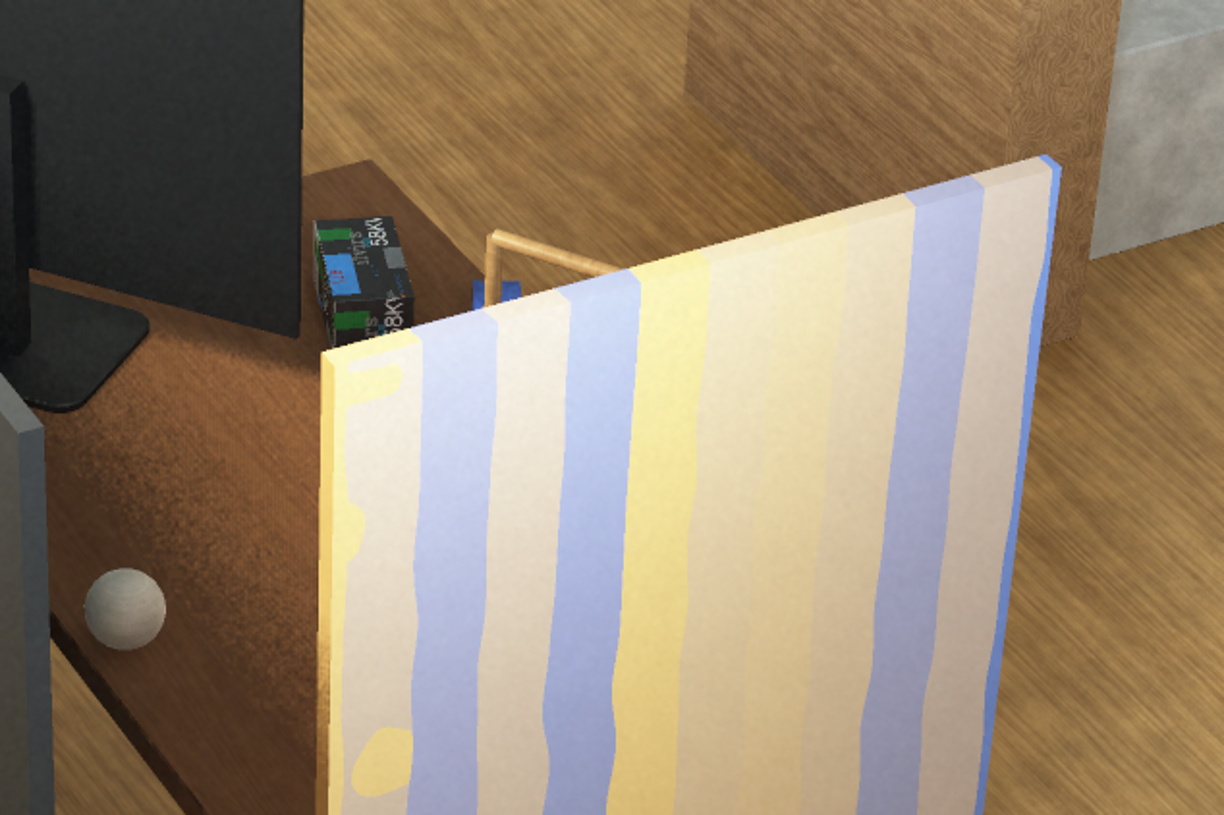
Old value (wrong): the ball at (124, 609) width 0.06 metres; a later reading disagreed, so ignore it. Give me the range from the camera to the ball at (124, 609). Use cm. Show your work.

True size ≈ 6.4 cm
Endpoints: (85, 609), (165, 609)
Apparent size = 165 - 85 = 80 px
Focal length ≈ 4750 px
Depth = focal length * true size / apparent size = 4750 * 6.4 / 80 = 380.0 cm
